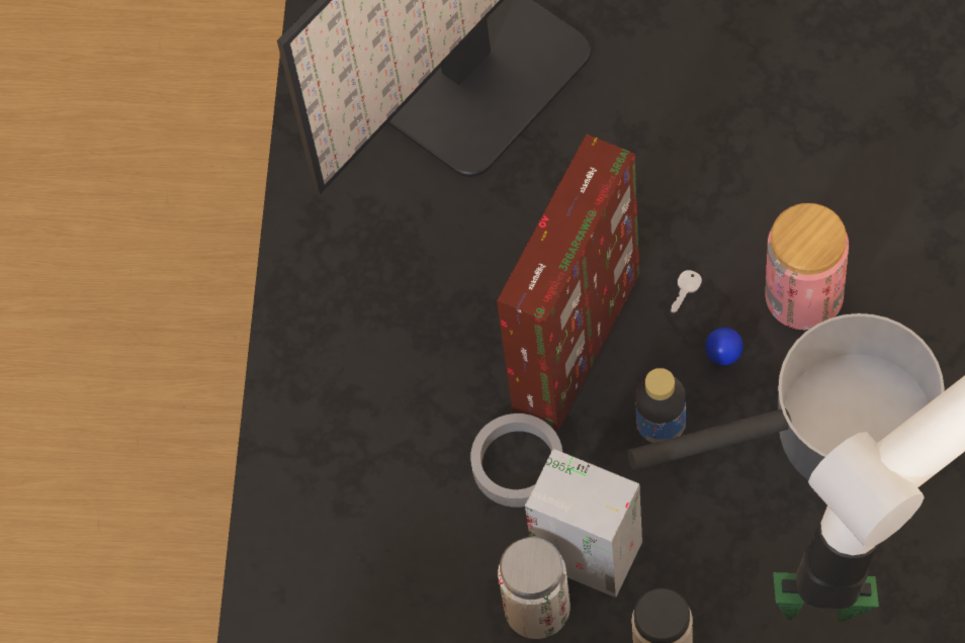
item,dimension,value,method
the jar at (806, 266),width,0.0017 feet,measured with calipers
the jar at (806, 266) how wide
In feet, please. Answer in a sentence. I think there's been a mix-up: it looks like 0.3 feet, not 0.0017 feet.
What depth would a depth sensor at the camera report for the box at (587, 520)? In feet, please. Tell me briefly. Approximately 9.7 feet.
